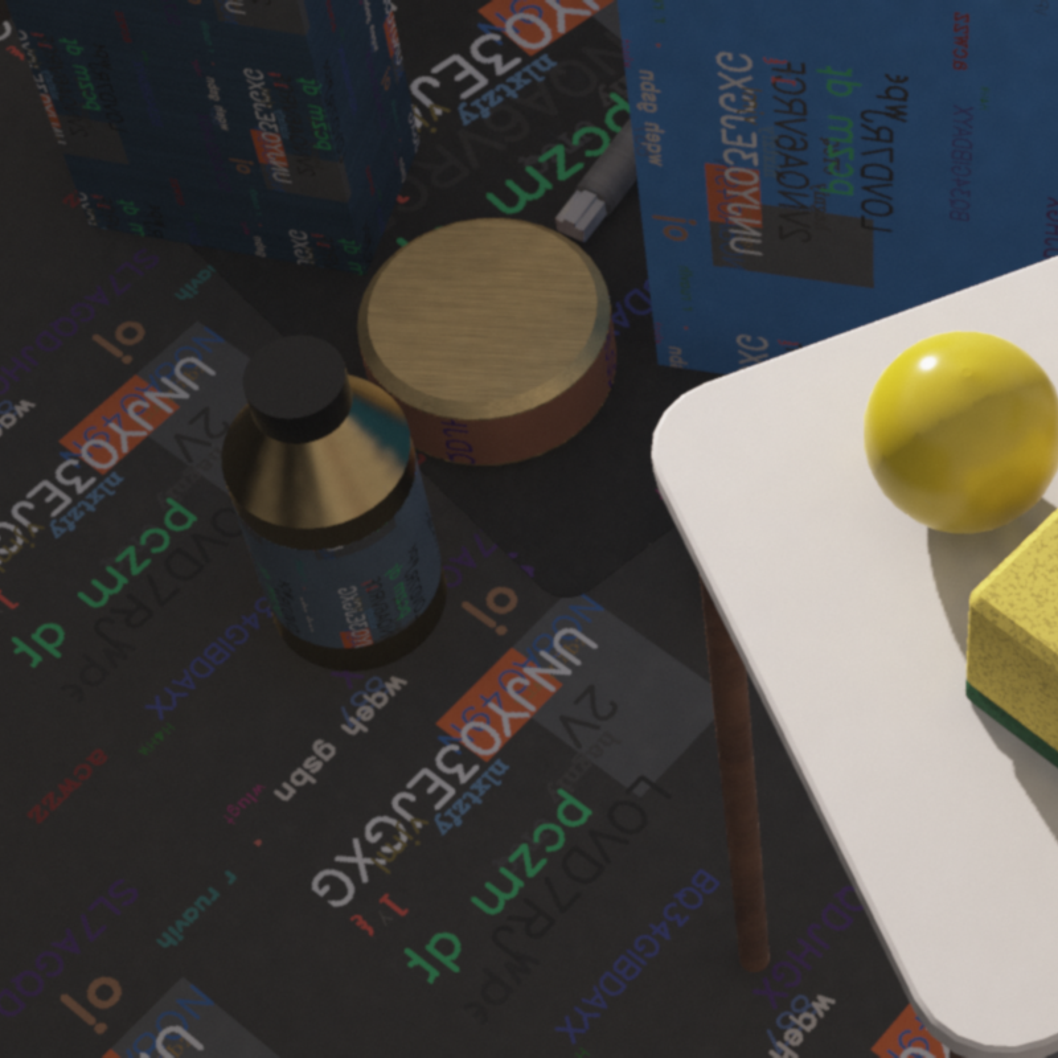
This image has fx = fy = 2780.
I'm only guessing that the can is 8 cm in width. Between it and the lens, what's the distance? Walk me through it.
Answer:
Actual size ≈ 8.3 cm
Opposite edges: (363, 362), (611, 321)
Size in the image = √((611 − 363)² + (362 − 321)²) = 251 px
Depth = focal length × actual size / size in the image = 2780 × 8.3 / 251 = 91.9 cm
